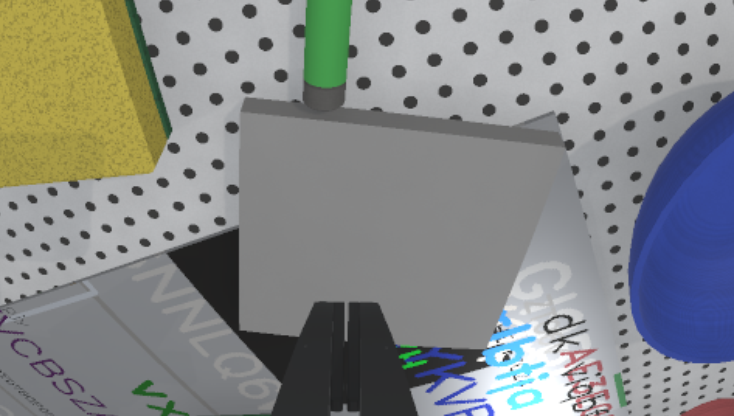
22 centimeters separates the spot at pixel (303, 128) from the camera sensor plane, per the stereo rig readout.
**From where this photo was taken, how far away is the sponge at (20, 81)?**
18.9 centimeters.

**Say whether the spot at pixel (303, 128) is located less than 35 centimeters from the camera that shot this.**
Yep.

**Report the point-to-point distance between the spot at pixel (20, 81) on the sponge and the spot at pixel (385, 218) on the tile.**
14.9 centimeters.

